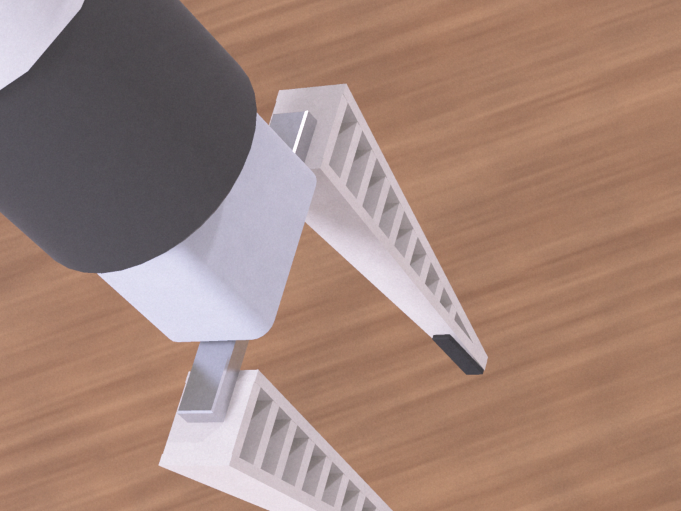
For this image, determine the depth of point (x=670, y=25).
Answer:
Around 104.2cm.
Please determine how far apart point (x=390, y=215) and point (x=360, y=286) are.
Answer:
Around 33.1cm.
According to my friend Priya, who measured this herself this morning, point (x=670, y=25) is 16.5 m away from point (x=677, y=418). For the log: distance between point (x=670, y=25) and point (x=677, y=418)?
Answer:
Roughly 16.5cm. The 16.5 m figure must have the wrong number or unit.
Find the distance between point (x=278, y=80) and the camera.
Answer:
Around 104cm.
